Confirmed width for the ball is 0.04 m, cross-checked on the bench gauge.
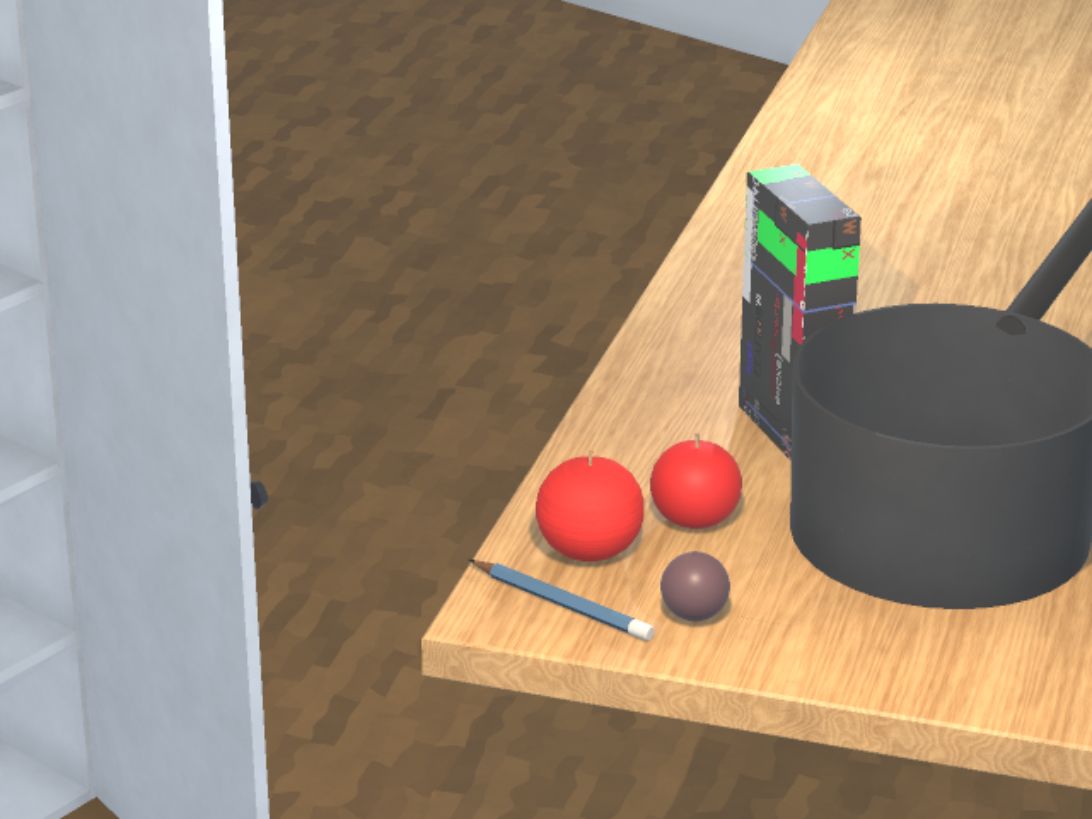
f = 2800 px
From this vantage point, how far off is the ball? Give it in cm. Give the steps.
Physical size = 4.0 cm (from the question)
Edges: (661, 586), (729, 586)
Apparent size = 729 - 661 = 68 px
Distance from the camera = focal length * physical size / apparent size = 2800 * 4.0 / 68 = 164.7 cm
